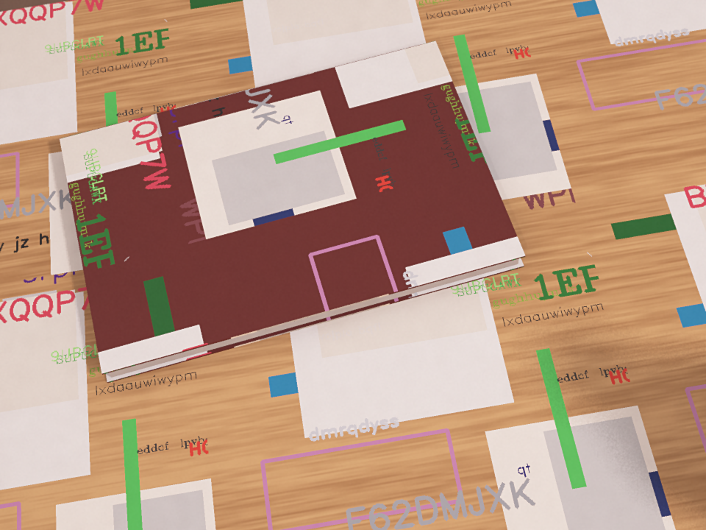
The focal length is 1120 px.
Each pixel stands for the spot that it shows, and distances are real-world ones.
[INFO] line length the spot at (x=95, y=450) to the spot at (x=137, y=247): 0.09 m.
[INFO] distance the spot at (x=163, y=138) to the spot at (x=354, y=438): 0.16 m.
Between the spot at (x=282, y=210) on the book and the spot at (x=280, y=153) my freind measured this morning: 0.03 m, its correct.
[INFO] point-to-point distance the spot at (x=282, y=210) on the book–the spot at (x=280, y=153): 0.03 m.
